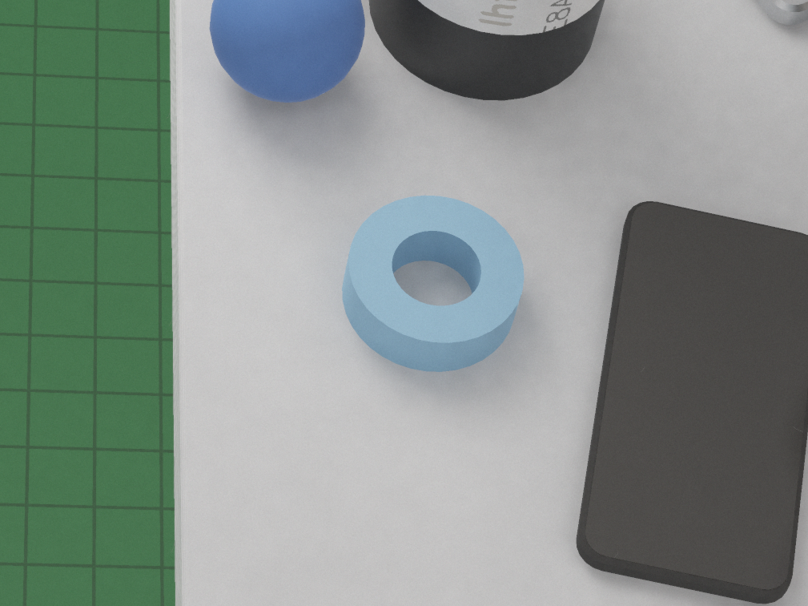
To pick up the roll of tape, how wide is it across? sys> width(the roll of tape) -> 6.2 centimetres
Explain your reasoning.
Real size = 6.2 cm (from the question)
Answer: 6.2 cm
